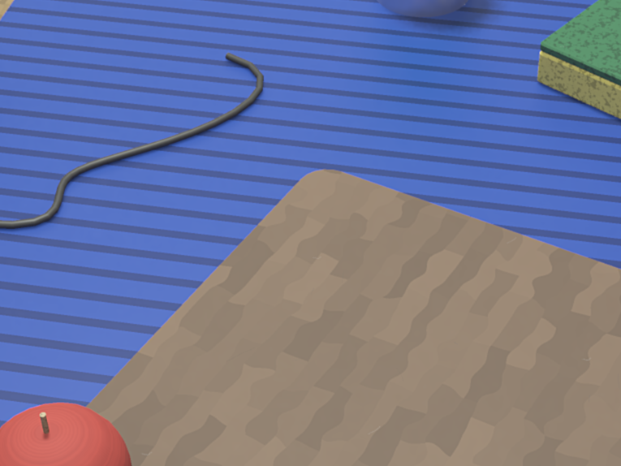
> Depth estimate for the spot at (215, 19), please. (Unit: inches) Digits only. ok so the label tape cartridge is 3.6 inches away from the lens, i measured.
36.1
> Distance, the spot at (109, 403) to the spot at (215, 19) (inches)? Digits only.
13.4
